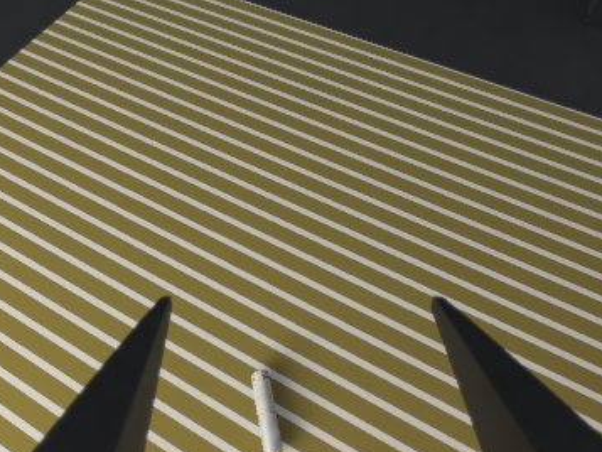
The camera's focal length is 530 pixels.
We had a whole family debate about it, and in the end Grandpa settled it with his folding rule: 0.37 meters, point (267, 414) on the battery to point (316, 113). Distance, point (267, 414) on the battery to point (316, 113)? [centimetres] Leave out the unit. 37
